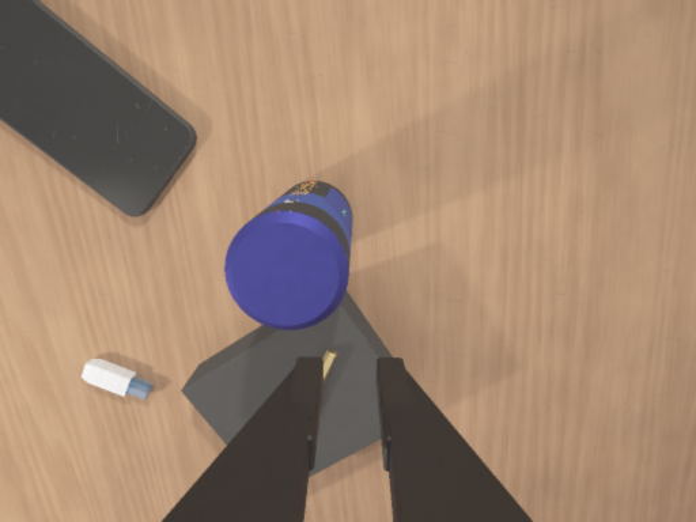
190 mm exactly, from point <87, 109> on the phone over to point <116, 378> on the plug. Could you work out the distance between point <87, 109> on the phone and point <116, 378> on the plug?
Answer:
190 mm
